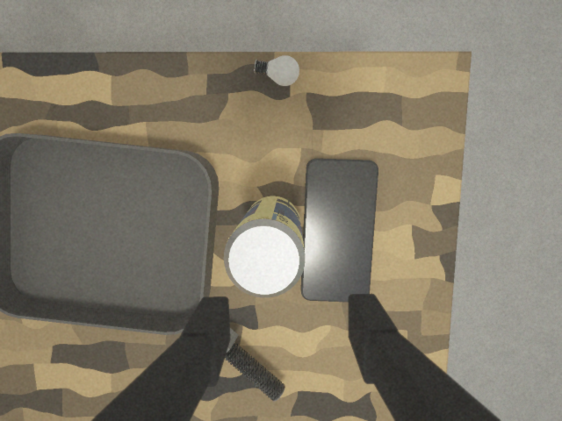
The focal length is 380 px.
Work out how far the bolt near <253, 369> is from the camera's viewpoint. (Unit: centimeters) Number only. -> 37.6
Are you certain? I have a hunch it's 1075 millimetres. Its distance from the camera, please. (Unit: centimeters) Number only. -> 37.6
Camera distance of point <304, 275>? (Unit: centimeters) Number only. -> 37.4
